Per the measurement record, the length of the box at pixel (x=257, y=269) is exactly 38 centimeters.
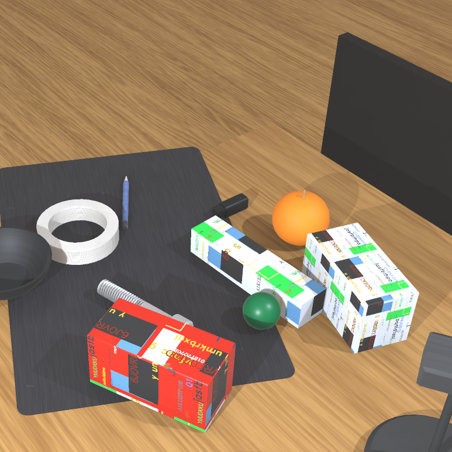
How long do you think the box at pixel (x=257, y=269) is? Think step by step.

Actual size ≈ 38.0 cm (from the question)
Answer: 38.0 cm
